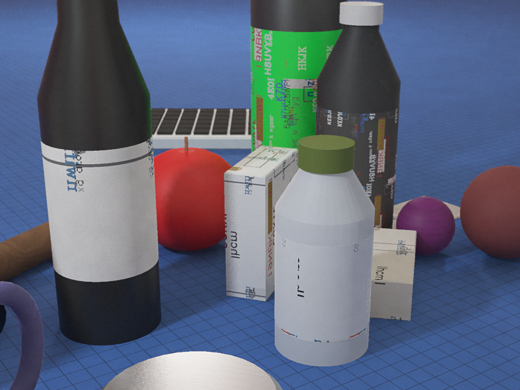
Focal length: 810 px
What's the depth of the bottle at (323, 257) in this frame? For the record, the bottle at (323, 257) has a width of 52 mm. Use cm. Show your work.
True size = 5.2 cm (from the question)
Opposite edges: (275, 250), (372, 250)
Size in the image = 372 - 275 = 97 px
Distance from the camera = focal length * true size / size in the image = 810 * 5.2 / 97 = 43.4 cm
